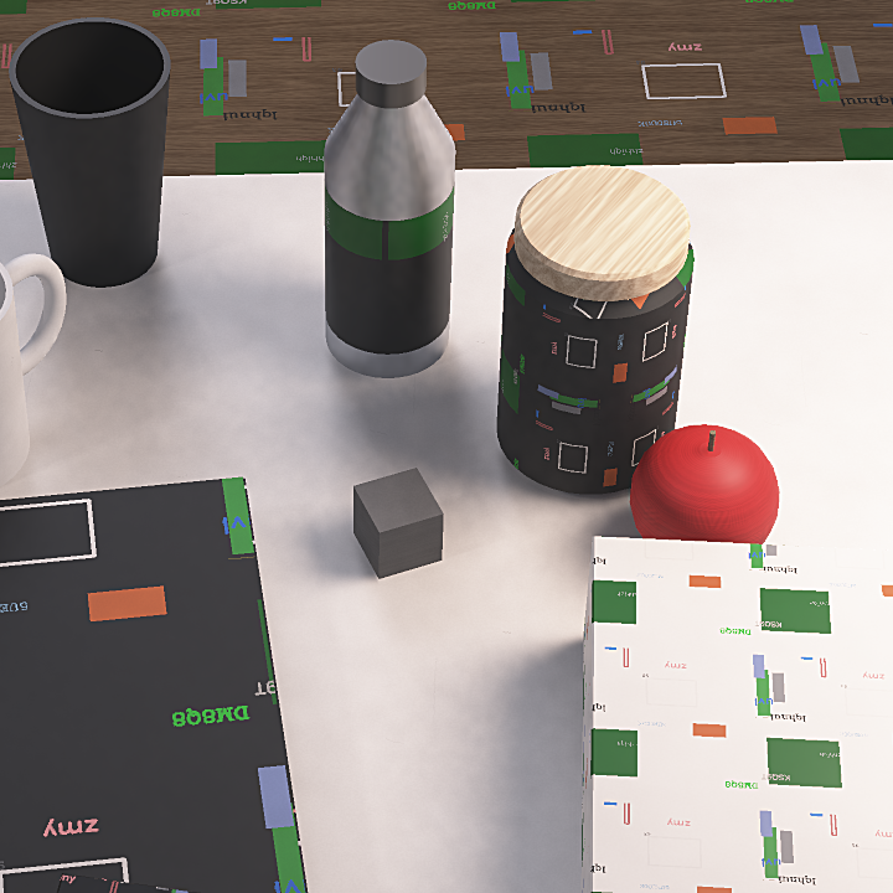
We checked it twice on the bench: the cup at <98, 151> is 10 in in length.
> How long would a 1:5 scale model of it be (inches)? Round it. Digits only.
2
